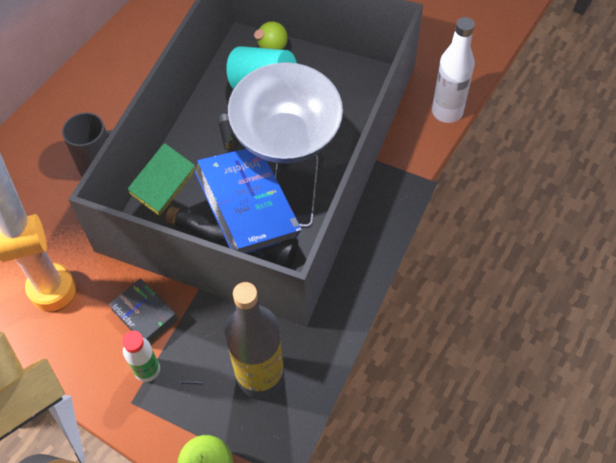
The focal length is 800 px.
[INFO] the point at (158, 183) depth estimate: 130 cm
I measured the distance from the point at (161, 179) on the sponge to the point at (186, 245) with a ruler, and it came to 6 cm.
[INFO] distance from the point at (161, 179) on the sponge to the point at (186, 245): 6 cm
